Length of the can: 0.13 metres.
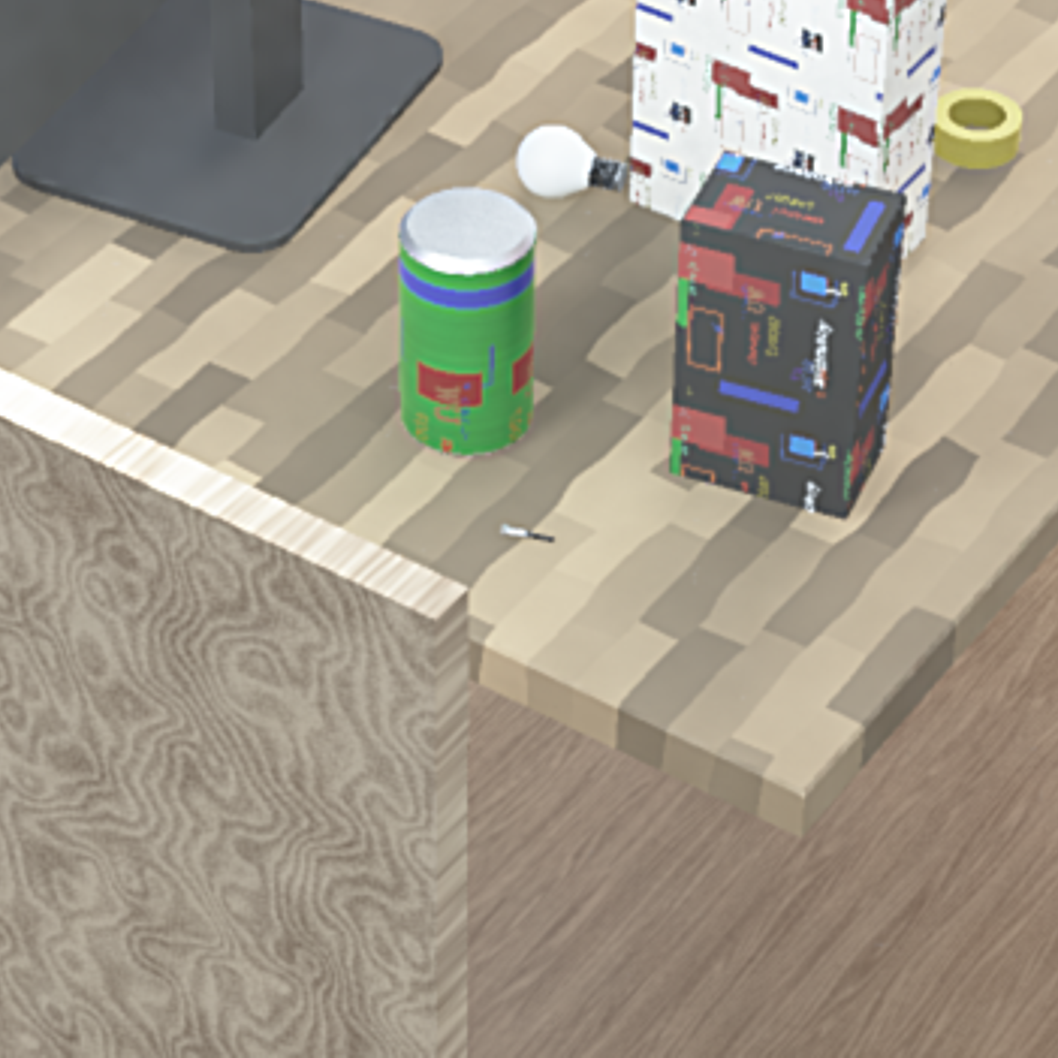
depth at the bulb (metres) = 2.07
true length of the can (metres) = 0.13
